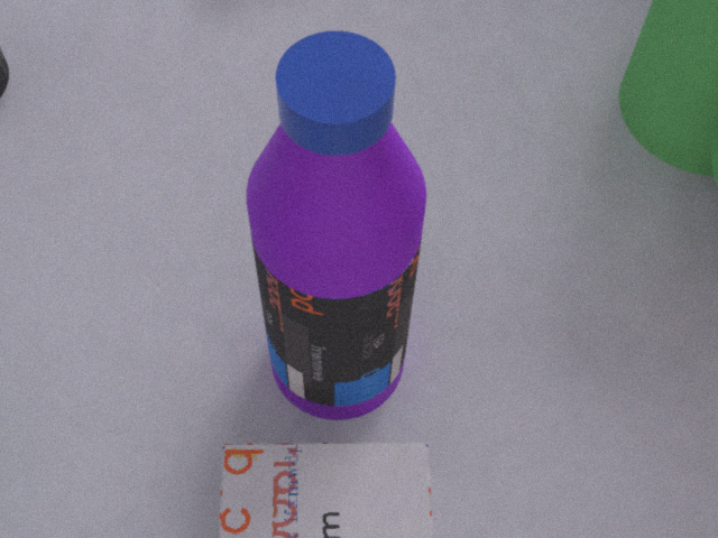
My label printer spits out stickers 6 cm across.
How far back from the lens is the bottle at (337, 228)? Around 26.7 cm.
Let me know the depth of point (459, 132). Around 44.9 cm.
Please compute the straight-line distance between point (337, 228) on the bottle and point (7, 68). Around 25.7 cm.
